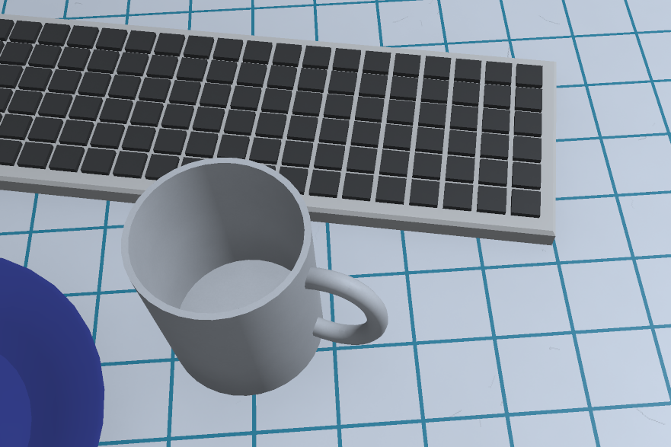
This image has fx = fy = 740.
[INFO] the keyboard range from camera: 44.8 centimetres
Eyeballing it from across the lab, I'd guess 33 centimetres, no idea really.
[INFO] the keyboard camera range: 44.8 centimetres
